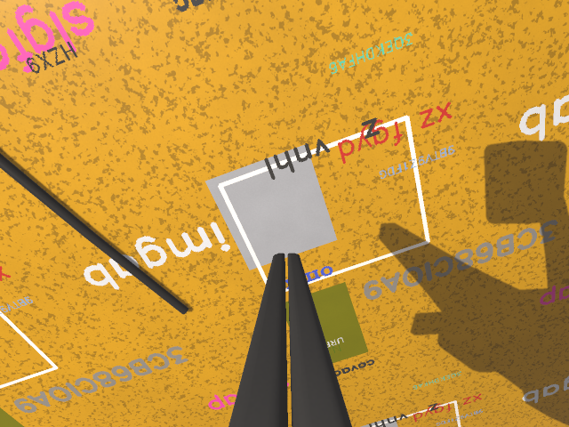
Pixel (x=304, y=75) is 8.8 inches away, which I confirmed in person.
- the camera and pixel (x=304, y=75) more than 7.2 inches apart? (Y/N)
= Y.
